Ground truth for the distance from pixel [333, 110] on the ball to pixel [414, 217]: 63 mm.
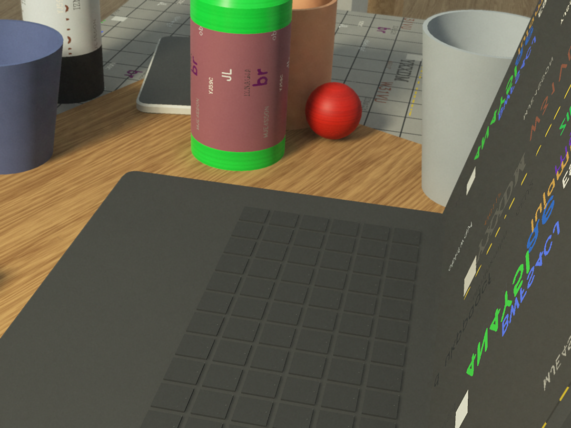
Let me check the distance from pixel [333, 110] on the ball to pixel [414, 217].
63 mm
